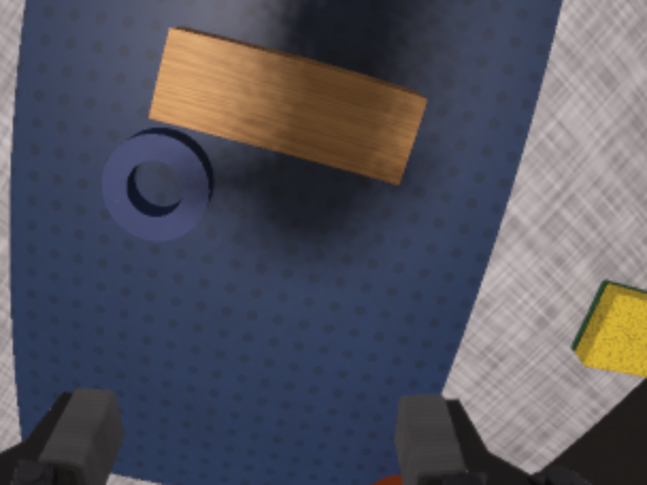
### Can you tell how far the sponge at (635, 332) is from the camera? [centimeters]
35

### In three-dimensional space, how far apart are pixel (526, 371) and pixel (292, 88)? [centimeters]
25

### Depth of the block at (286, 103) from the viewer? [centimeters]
28

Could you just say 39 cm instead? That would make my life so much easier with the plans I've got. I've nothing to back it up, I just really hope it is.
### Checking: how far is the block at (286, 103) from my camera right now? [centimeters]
28

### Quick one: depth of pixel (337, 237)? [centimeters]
34

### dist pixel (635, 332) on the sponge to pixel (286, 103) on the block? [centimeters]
27

